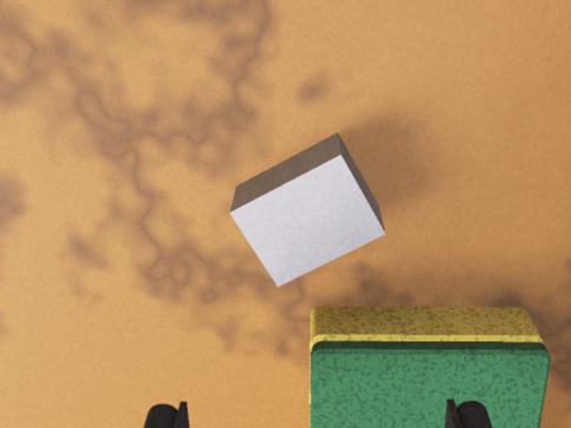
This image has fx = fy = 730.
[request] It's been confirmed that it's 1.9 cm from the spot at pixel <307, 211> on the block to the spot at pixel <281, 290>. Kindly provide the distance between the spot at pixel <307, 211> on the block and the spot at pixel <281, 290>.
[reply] 1.9 cm.
